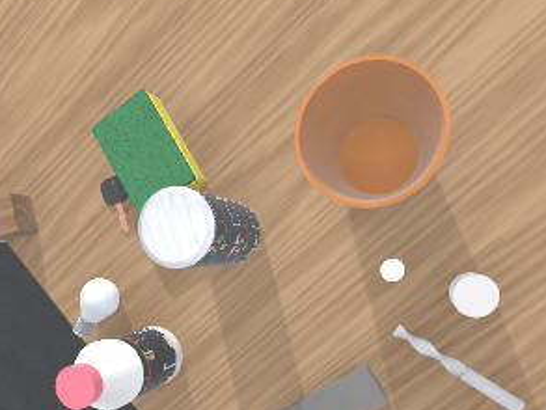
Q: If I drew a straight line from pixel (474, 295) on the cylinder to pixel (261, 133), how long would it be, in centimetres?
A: A straight line from pixel (474, 295) on the cylinder to pixel (261, 133) would be 20.8 centimetres long.
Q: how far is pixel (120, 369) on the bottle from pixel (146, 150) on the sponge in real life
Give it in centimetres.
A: Measured in 3D, the distance from pixel (146, 150) on the sponge to pixel (120, 369) on the bottle is 18.4 centimetres.
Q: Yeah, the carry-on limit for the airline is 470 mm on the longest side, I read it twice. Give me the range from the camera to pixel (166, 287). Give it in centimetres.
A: The scene depth at pixel (166, 287) is 54.1 centimetres.
